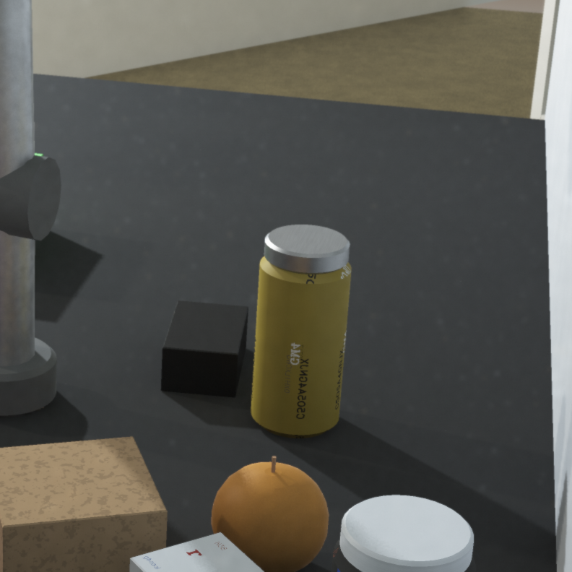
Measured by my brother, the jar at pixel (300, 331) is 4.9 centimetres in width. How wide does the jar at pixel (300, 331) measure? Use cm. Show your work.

Real size = 4.9 cm (your figure)
Answer: 4.9 cm
